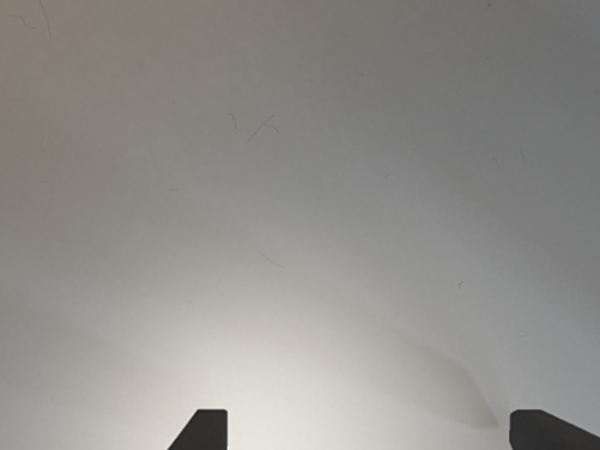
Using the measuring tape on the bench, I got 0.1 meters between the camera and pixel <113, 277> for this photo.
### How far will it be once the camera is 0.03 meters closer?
That would be 0.07 meters.

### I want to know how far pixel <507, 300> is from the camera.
The camera is 0.11 meters from pixel <507, 300>.

